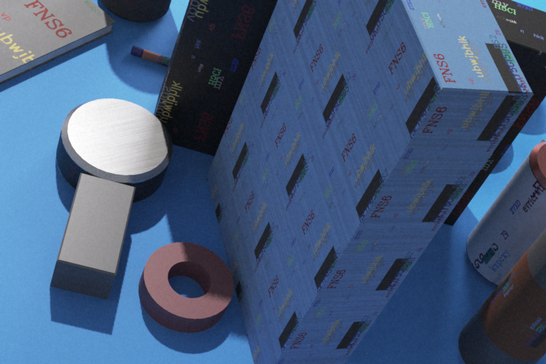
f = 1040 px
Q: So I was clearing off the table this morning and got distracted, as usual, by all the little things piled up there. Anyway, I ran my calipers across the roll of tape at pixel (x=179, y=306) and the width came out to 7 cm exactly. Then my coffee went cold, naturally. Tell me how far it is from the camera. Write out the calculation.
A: Physical size ≈ 7.0 cm (your figure)
Endpoints: (144, 267), (226, 307)
Size in the image = √((226 - 144)² + (307 - 267)²) = 91 px
Distance from the camera = focal length × physical size / size in the image = 1040 × 7.0 / 91 = 80.0 cm
